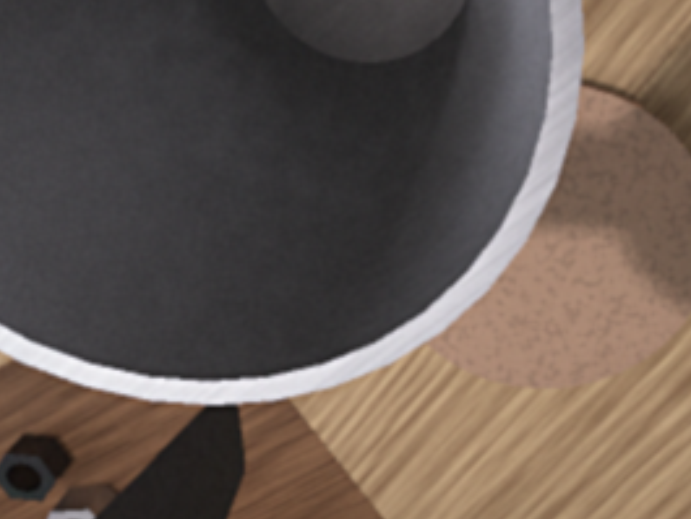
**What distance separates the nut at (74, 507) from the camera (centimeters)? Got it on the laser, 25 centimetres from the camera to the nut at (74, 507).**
25 centimetres.

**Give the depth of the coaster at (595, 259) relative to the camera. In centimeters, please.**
19 centimetres.

